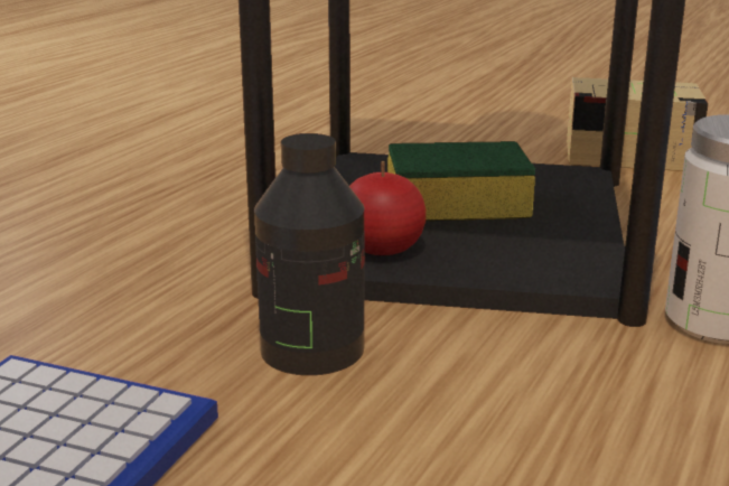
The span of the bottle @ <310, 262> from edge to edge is 5.9 centimeters.
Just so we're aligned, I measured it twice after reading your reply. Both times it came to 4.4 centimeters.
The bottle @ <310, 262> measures 4.4 centimeters across.
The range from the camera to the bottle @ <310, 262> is 39.9 centimeters.
